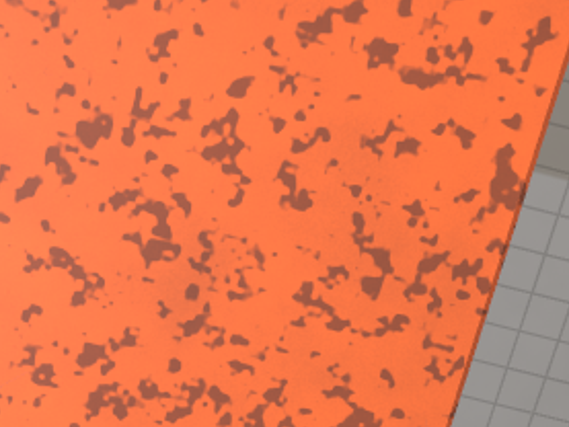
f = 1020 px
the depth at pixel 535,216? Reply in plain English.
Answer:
Pixel 535,216 has a depth from the camera of 91.6 cm.
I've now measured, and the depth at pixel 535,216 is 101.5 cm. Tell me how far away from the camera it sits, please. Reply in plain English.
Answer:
Along the camera's viewing axis, pixel 535,216 is 101.5 cm out.
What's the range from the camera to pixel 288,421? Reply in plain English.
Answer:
The camera sees pixel 288,421 at a depth of 35.4 cm.
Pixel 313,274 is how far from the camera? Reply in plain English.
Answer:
The z-distance from the camera to pixel 313,274 is 34.1 cm.
